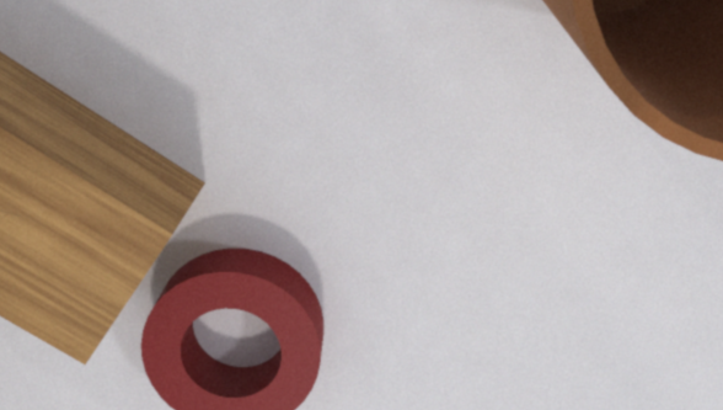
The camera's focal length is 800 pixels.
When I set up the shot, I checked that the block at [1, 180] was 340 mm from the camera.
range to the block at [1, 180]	340 mm
